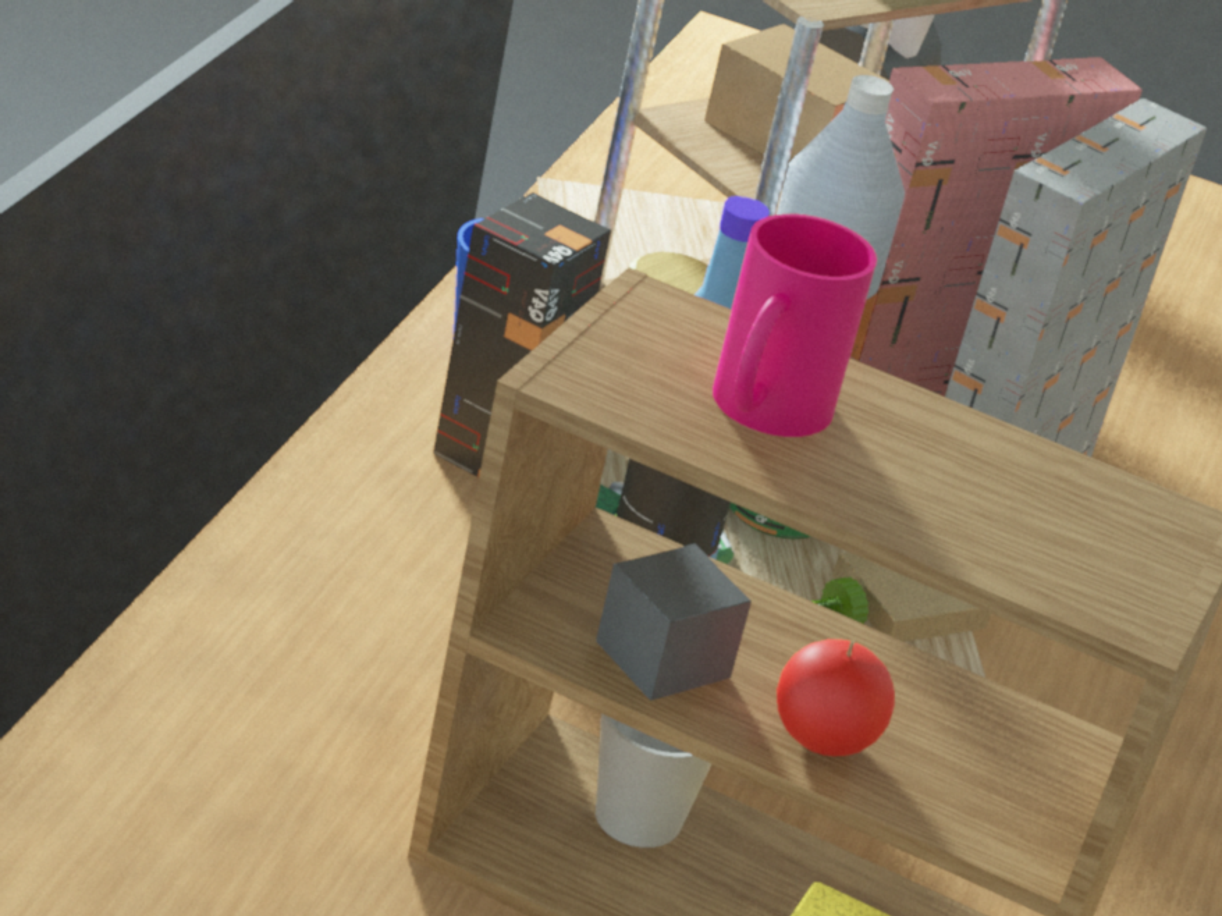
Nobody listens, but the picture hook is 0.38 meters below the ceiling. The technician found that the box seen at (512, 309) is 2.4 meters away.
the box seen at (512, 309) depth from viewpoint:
2.4 meters
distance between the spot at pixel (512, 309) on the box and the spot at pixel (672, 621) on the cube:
0.63 meters
